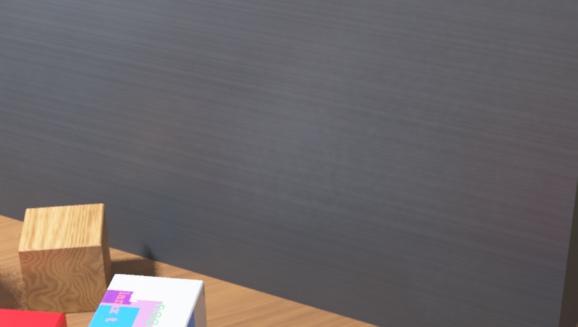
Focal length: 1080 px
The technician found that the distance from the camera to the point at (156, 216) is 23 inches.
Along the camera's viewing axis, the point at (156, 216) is 23 inches out.
